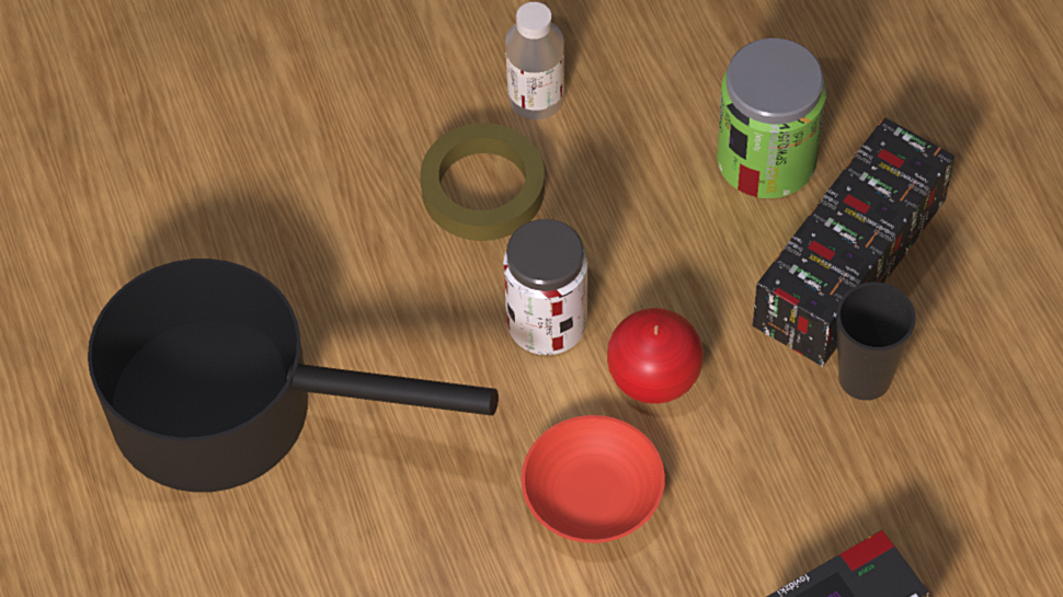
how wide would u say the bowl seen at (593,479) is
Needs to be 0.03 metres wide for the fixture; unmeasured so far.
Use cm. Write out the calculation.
Distance ~ 217.7 cm
Edges: (522, 479), (663, 479)
Size in pixels = 663 - 522 = 141 px
Focal length ~ 2660 px
True size = distance * size in pixels / focal length = 217.7 * 141 / 2660 = 11.5 cm
